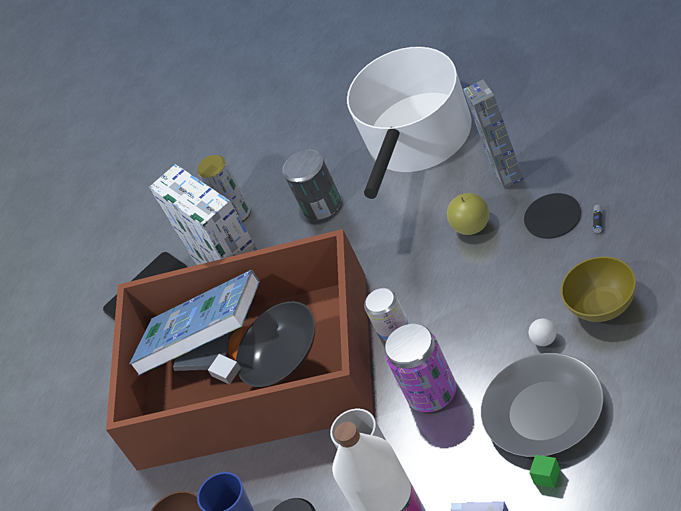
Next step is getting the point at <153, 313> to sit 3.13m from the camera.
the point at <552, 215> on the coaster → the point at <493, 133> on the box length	0.17m
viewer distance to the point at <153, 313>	2.7m
